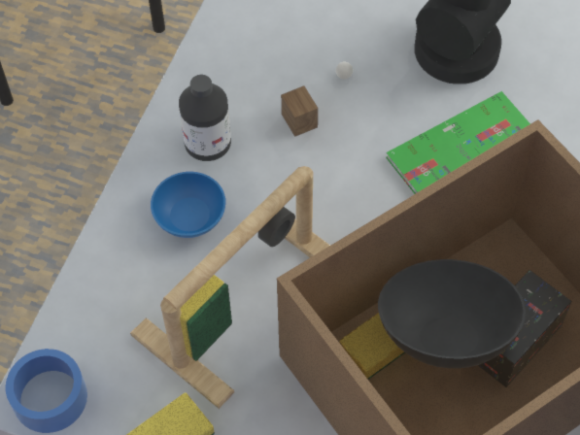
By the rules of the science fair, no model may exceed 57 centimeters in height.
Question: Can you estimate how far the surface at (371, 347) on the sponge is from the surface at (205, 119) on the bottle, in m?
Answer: approx. 0.39 metres

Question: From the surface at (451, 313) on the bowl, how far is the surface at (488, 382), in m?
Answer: approx. 0.11 metres

